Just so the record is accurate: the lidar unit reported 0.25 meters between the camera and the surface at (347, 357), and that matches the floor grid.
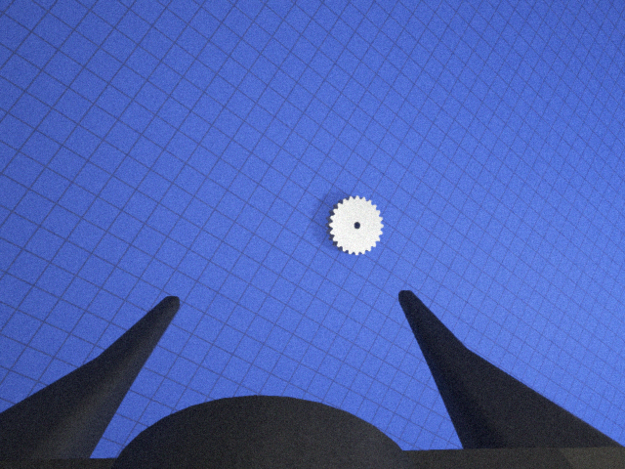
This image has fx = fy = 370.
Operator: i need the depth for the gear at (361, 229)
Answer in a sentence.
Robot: The distance from the camera to the gear at (361, 229) is 0.243 meters.
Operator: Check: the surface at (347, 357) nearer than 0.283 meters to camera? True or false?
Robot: true
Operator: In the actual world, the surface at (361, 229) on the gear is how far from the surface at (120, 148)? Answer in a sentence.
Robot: Going straight from the surface at (361, 229) on the gear to the surface at (120, 148) covers 0.151 meters.
